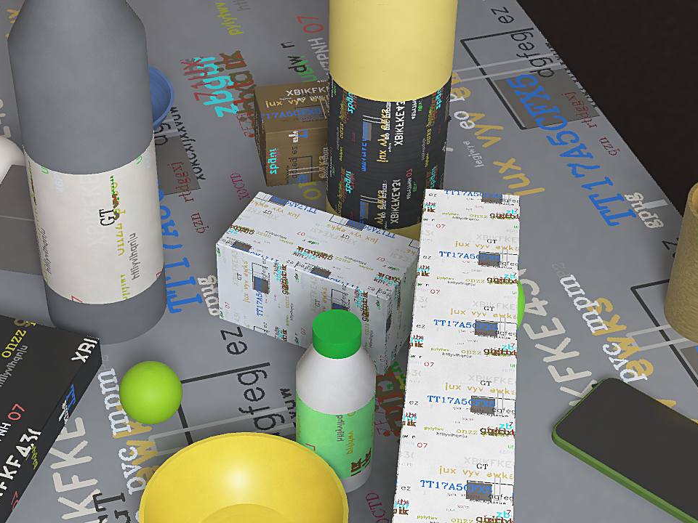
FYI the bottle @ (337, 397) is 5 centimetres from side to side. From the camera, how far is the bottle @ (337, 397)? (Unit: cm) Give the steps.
Physical span ≈ 5.0 cm (as stated)
Edge pixels: (296, 399), (375, 402)
Span in the image = √((375 - 296)² + (402 - 399)²) = 79 px
Focal length ≈ 1490 px
Distance from the camera = focal length × physical span / span in the image = 1490 × 5.0 / 79 = 94.3 cm
